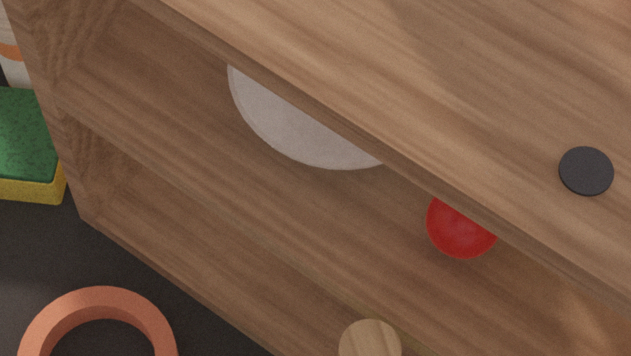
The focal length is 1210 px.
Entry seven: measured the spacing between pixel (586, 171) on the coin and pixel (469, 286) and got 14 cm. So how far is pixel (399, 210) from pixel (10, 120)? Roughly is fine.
26 cm
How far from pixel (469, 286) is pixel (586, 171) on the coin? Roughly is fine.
14 cm
